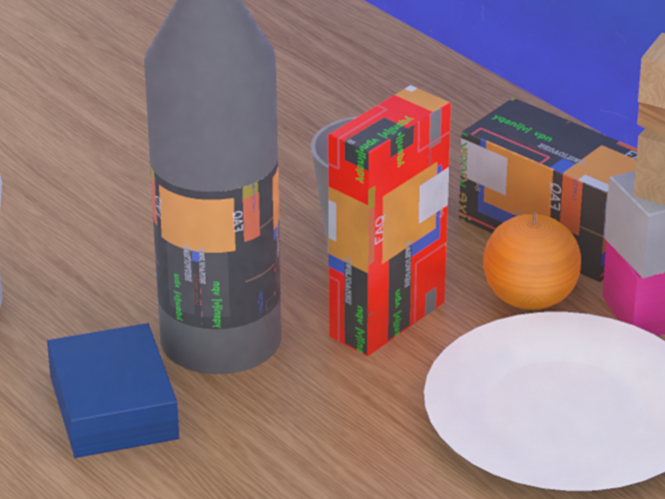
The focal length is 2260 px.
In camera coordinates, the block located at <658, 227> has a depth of 158 centimetres.
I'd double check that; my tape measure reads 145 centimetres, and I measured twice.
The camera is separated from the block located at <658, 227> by 145 centimetres.
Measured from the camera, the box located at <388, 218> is 144 centimetres away.
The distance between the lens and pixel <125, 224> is 162 centimetres.
